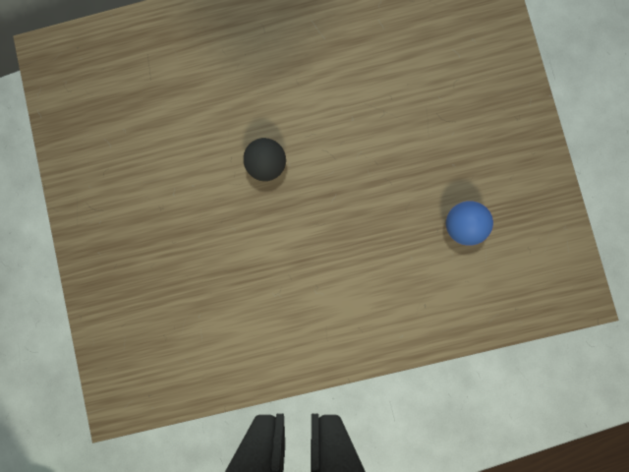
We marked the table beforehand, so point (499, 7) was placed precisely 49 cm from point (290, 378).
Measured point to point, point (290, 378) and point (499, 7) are 49 cm apart.
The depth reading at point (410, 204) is 47 cm.
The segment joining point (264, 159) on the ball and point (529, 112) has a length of 31 cm.
